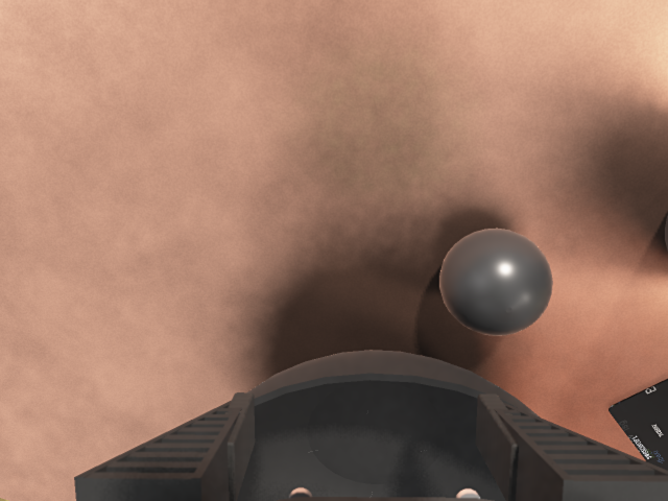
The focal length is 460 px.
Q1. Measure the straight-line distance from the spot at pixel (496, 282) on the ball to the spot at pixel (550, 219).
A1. 5.2 cm

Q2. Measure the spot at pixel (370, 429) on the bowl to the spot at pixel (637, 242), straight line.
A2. 15.5 cm

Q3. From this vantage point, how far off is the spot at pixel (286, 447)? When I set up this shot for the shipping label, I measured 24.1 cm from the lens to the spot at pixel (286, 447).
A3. 24.1 cm

